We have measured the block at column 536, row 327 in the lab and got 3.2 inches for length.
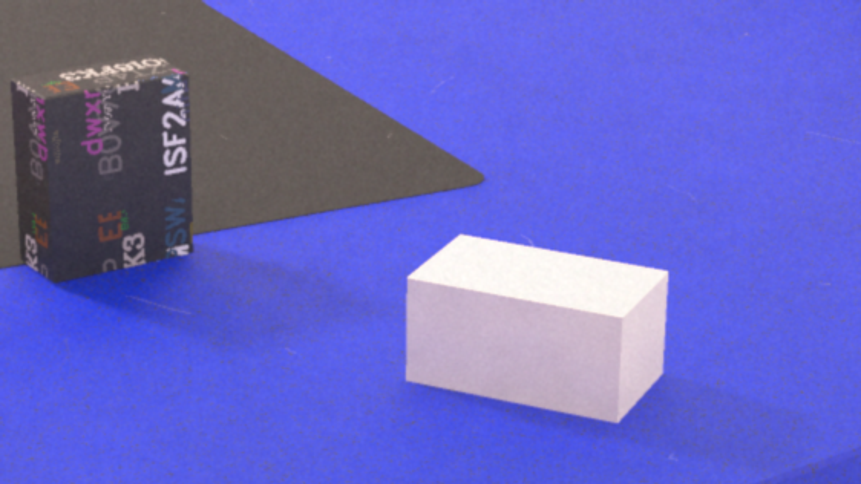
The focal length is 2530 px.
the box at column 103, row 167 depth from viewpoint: 33.5 inches
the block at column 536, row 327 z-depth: 30.2 inches
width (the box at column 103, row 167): 2.3 inches
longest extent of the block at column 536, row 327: 3.2 inches
